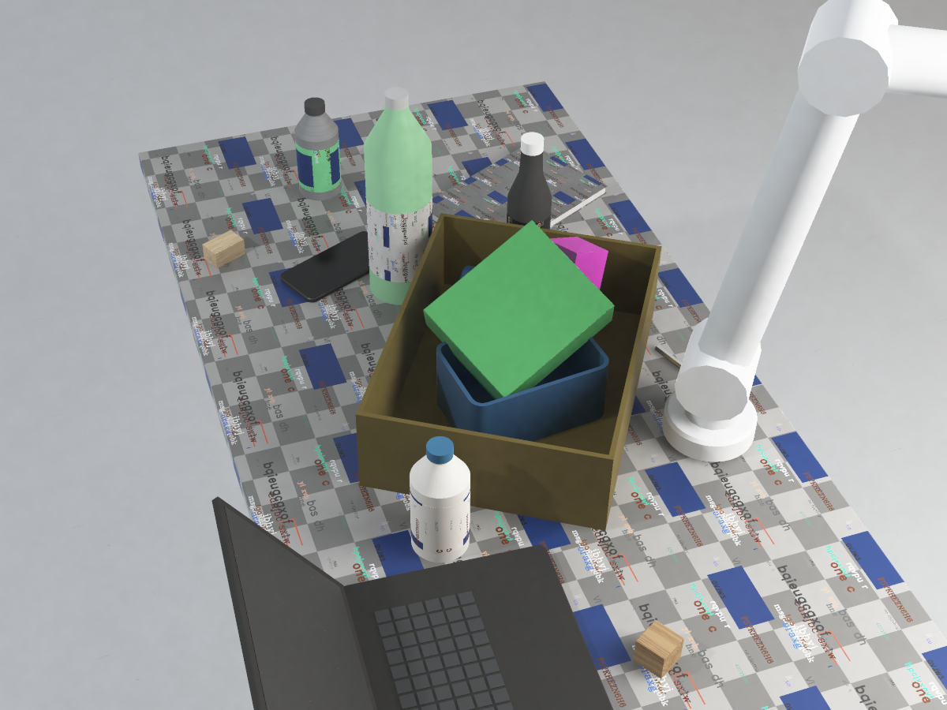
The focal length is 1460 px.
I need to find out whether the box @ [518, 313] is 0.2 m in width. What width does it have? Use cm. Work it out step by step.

Depth ≈ 178.5 cm
Edges: (462, 362), (575, 265)
Span in pixels = √((575 − 462)² + (362 − 265)²) = 149 px
Actual span = depth × span in pixels / focal length = 178.5 × 149 / 1460 = 18.2 cm
